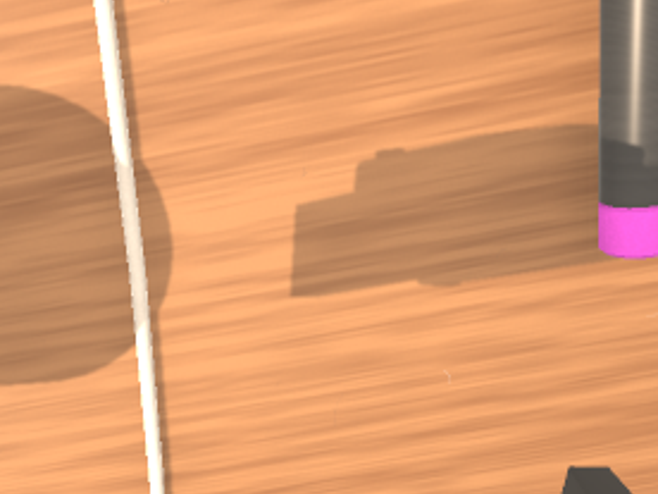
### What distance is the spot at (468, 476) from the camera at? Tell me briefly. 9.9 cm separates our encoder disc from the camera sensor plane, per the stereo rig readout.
Maybe 19.7 cm.

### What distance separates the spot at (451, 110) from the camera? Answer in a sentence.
That's 16.7 cm.

